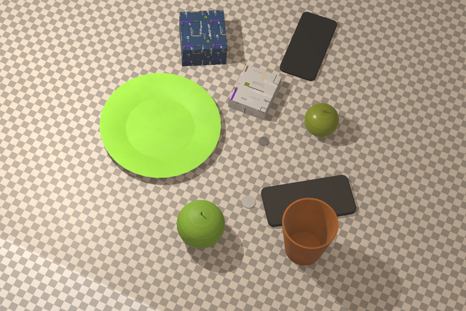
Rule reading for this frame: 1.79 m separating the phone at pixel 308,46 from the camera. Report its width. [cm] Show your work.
Depth ≈ 179.0 cm (from the question)
Endpoints: (291, 39), (325, 53)
Size in pixels = √((325 - 291)² + (53 - 39)²) = 37 px
Focal length ≈ 1070 px
Physical size = depth × size in pixels / focal length = 179.0 × 37 / 1070 = 6.2 cm
